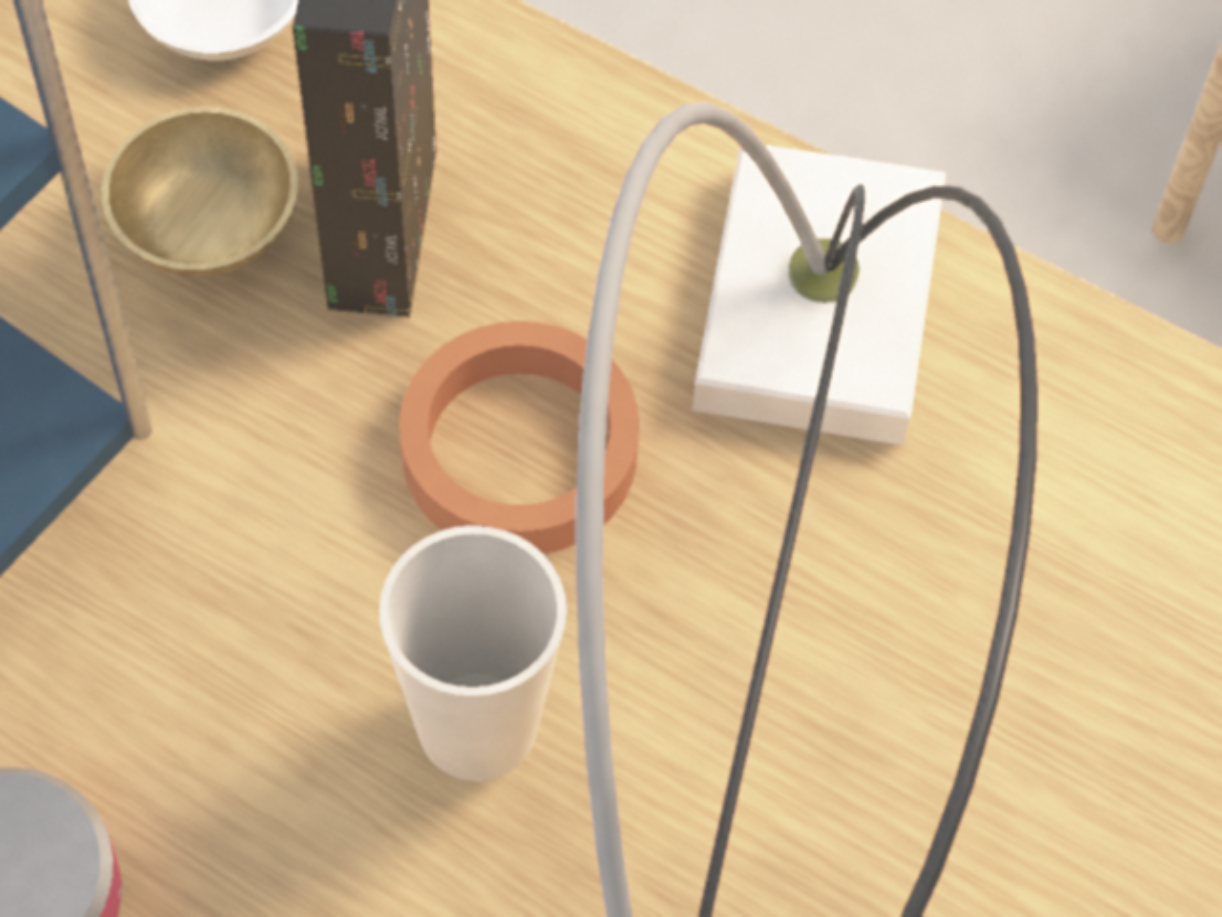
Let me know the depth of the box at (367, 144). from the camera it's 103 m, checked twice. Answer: About 103 centimetres, going by the photo. Is 103 m a typo?
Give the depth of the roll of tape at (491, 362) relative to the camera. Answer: 112 centimetres.
